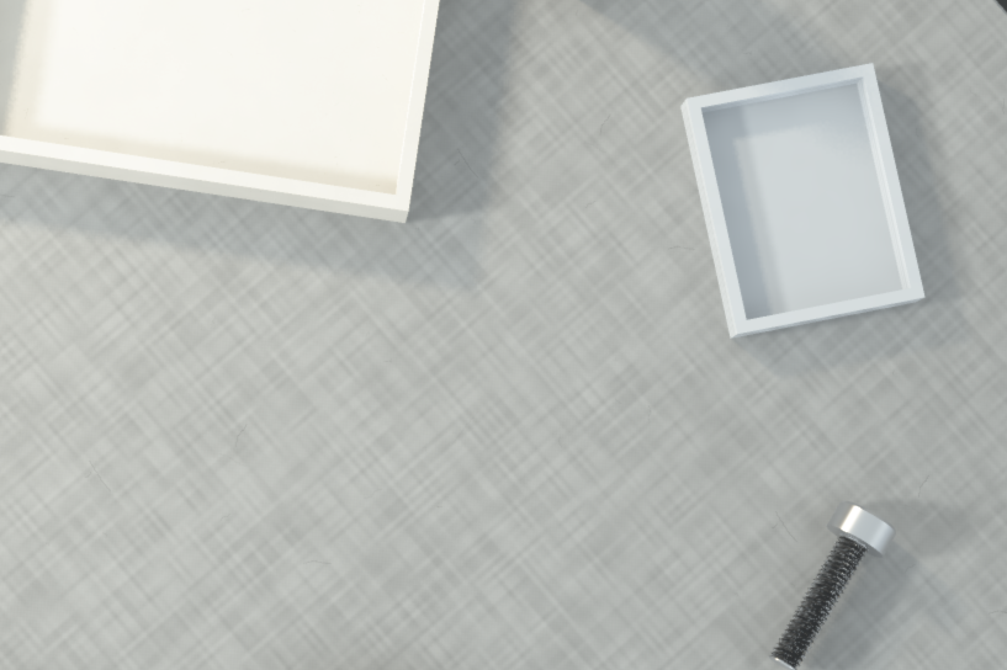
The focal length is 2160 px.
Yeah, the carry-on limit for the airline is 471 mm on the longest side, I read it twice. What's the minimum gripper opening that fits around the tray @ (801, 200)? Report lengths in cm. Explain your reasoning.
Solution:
Distance from the camera ≈ 104.8 cm
Opposite edges: (705, 220), (898, 179)
Size in pixels = √((898 − 705)² + (220 − 179)²) = 197 px
Physical size = distance from the camera × size in pixels / focal length = 104.8 × 197 / 2160 = 9.6 cm
